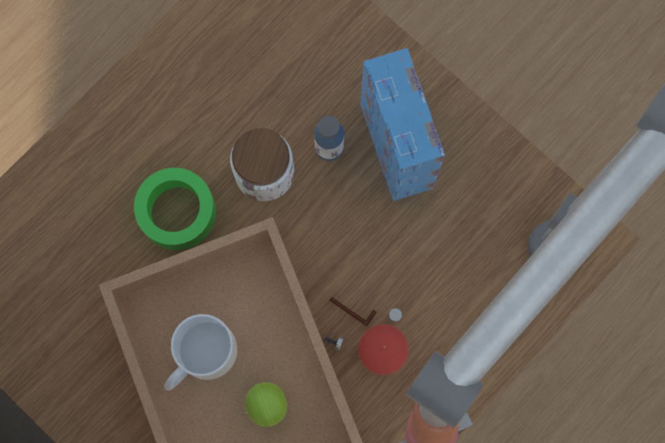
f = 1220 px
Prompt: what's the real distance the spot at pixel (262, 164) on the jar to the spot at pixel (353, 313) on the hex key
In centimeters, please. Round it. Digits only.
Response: 26

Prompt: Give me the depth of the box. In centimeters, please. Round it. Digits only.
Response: 161

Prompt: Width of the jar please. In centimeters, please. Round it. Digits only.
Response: 8

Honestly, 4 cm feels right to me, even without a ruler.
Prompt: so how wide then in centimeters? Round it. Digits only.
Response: 8

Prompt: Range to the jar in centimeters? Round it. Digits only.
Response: 170

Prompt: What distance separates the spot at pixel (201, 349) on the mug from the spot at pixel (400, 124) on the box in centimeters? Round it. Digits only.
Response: 44

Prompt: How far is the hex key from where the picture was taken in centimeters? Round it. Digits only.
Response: 176

